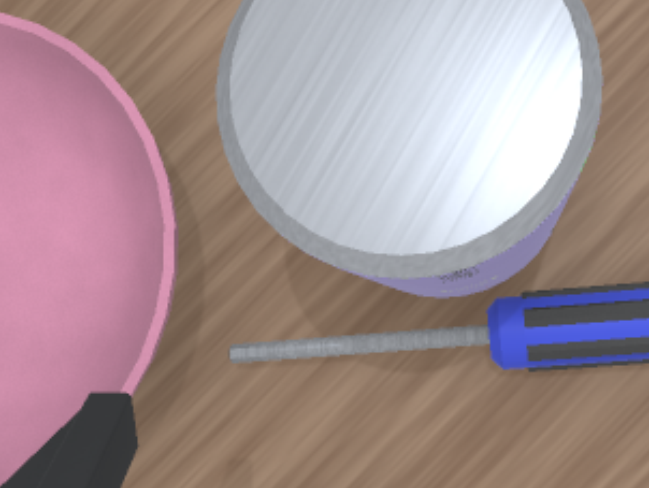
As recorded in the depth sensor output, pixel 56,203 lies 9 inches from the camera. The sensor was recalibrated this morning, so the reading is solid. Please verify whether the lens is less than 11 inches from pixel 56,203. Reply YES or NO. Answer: YES
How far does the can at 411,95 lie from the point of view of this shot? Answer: 5 inches
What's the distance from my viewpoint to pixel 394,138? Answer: 5 inches
